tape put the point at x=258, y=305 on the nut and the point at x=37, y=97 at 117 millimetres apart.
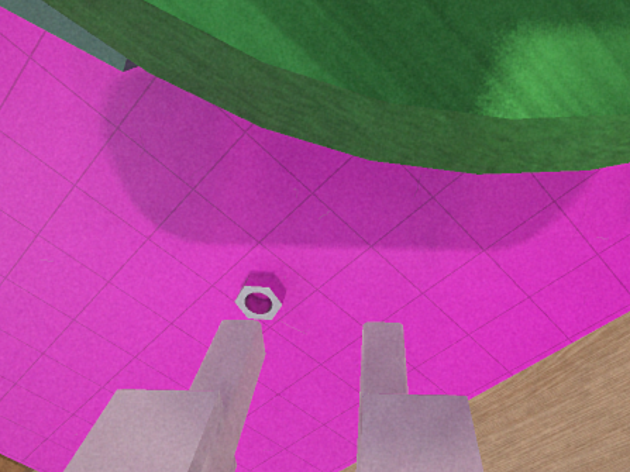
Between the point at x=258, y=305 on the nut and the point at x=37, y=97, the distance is 117 millimetres.
